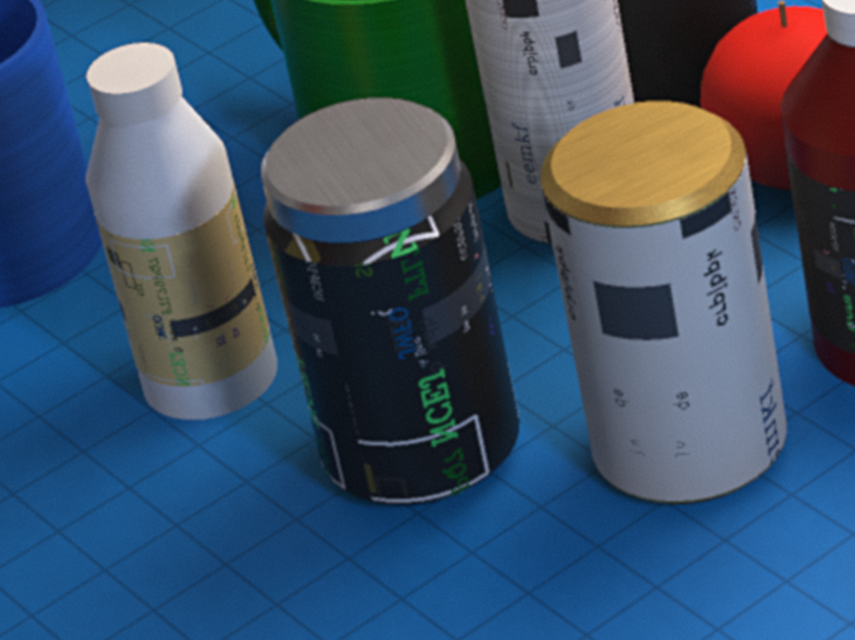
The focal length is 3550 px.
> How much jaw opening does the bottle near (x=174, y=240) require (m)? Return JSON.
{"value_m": 0.048}
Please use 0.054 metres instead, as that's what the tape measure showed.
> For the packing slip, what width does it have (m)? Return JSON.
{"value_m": 0.054}
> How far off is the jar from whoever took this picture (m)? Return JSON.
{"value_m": 1.296}
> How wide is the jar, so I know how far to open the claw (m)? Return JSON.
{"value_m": 0.077}
